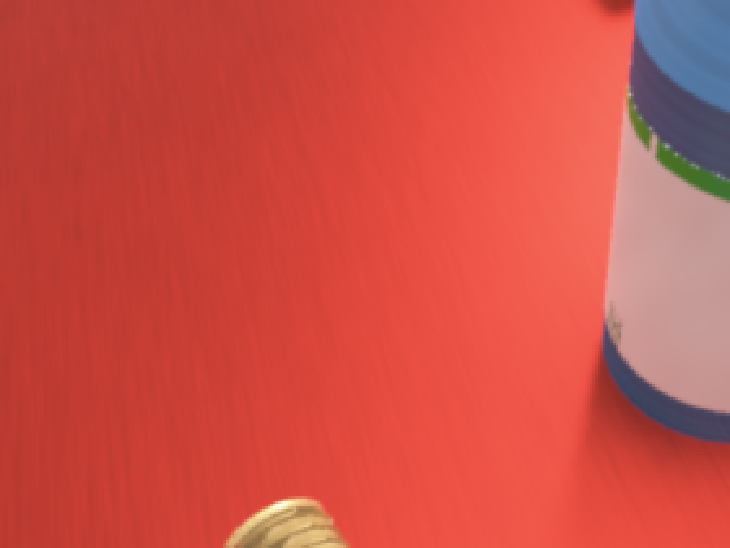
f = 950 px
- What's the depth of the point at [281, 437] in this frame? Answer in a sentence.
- In camera coordinates, the point at [281, 437] has a depth of 25.9 centimetres.
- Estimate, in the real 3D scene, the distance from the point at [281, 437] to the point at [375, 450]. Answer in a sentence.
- Taking depth into account, the point at [281, 437] and the point at [375, 450] are 2.6 centimetres apart.
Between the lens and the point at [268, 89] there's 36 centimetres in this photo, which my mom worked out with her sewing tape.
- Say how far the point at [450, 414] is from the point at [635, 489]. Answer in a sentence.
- Taking depth into account, the point at [450, 414] and the point at [635, 489] are 5.4 centimetres apart.
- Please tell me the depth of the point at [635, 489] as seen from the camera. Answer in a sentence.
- The z-distance from the camera to the point at [635, 489] is 23.4 centimetres.
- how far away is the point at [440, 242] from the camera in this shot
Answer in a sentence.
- The depth of the point at [440, 242] is 30 centimetres.
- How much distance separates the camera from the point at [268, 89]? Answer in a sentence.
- The range from the camera to the point at [268, 89] is 36 centimetres.
